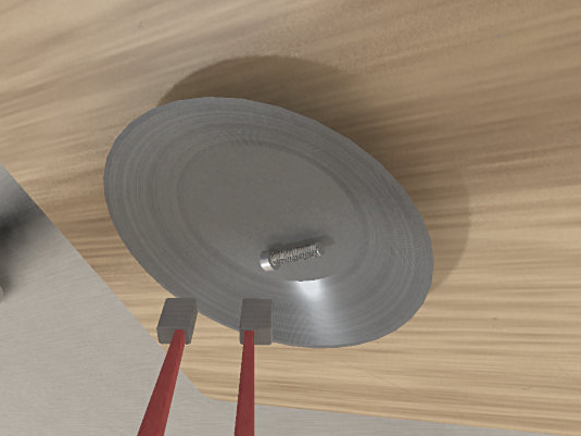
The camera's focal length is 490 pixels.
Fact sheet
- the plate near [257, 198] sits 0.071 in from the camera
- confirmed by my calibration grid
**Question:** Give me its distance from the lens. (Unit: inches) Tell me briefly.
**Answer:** Roughly 10.2 in. The 0.071 in figure must have the wrong number or unit.

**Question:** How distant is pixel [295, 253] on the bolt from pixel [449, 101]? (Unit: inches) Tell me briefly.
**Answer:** Approximately 4.5 in.

